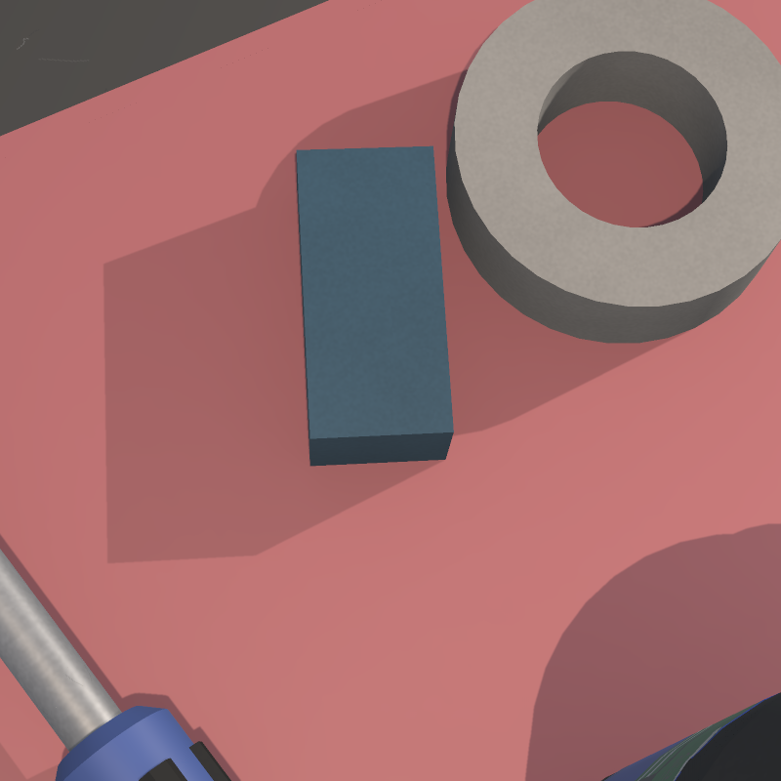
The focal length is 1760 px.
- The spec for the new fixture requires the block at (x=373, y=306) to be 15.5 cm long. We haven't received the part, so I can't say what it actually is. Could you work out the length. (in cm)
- 5.2 centimetres
